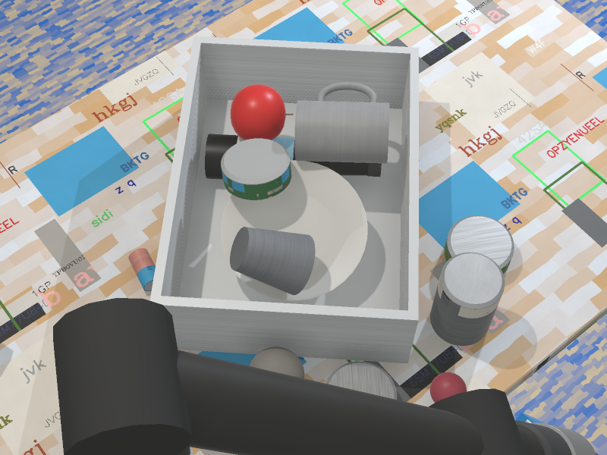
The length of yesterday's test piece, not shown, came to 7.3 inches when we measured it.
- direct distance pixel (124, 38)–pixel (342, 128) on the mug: 63.7 inches.
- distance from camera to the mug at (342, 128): 45.9 inches.
